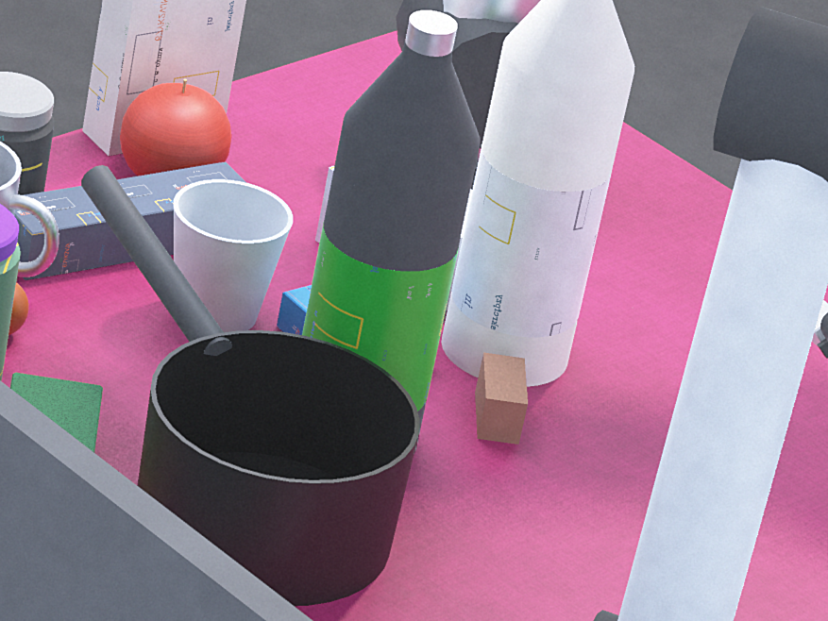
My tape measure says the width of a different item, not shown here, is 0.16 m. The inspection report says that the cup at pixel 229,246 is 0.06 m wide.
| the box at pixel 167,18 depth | 2.56 m |
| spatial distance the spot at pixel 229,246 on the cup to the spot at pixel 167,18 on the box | 0.21 m |
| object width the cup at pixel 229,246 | 0.06 m |
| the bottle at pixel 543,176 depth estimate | 2.36 m |
